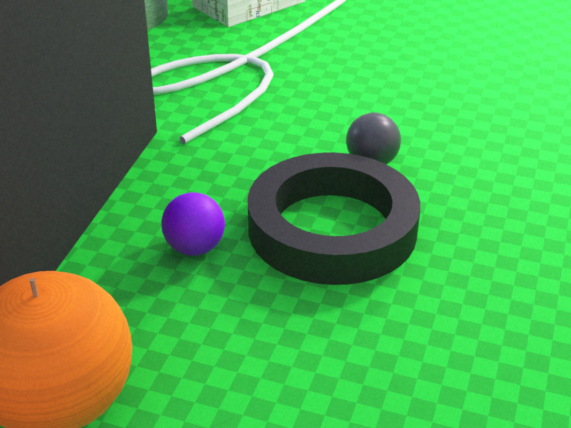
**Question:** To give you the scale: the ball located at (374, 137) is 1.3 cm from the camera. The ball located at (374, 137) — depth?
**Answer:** That 1.3 cm doesn't fit this picture. I'd estimate 62 cm.

